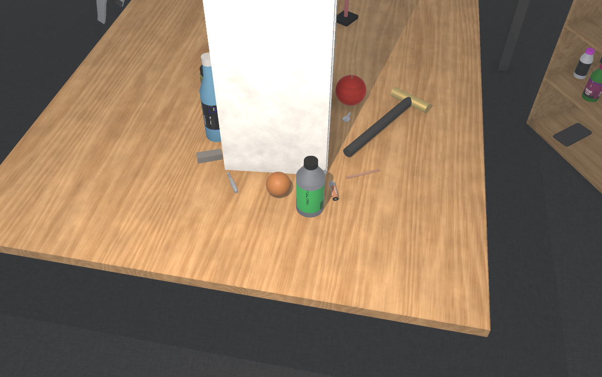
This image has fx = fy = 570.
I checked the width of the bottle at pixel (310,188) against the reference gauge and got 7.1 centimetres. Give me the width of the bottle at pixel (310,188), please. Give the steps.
Real size: about 7.1 cm, as given
So the width is 7.1 cm.
